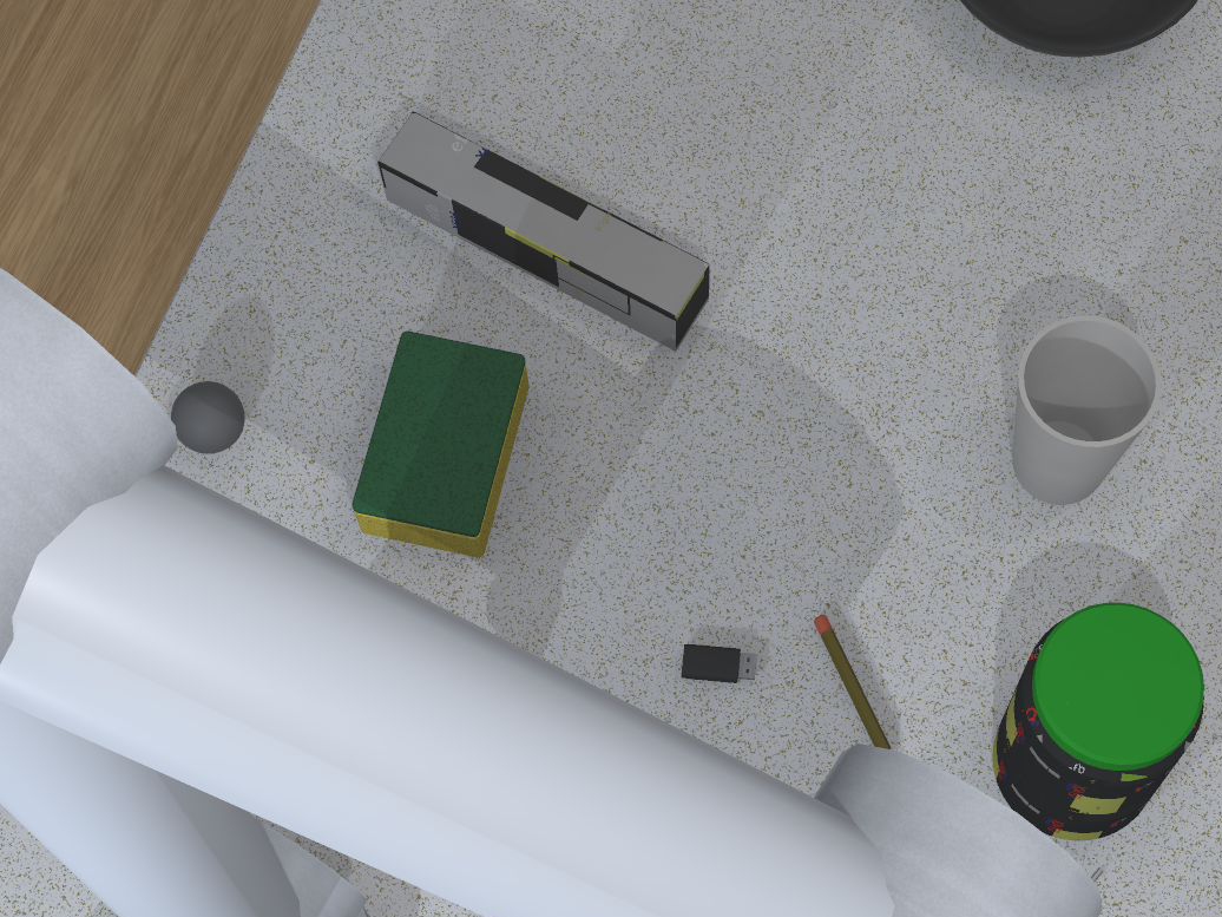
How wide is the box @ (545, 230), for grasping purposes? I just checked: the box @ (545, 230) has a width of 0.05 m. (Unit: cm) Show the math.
Actual size ≈ 5.0 cm (as stated)
So the width is 5.0 cm.
